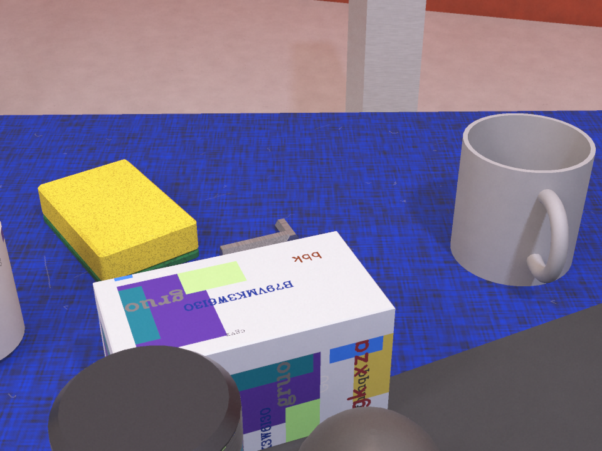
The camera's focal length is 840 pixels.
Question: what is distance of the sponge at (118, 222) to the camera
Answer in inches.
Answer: 22.1

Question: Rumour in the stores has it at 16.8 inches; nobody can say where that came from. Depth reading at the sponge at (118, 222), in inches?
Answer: 22.1

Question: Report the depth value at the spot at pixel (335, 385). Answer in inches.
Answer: 16.7

